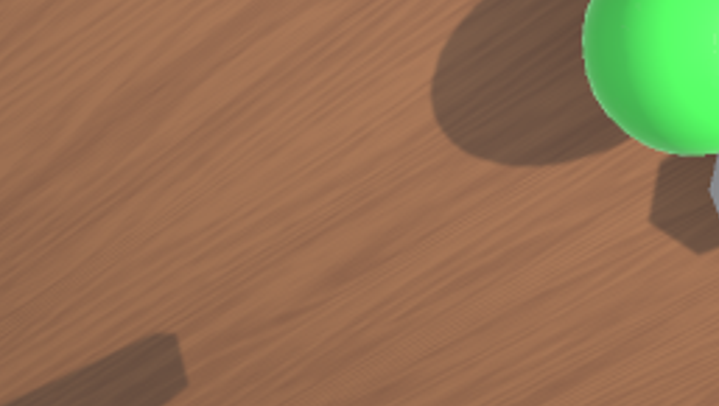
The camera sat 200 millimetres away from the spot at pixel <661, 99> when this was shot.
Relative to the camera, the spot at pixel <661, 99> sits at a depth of 200 millimetres.
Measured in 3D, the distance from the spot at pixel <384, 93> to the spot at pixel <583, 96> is 68 millimetres.
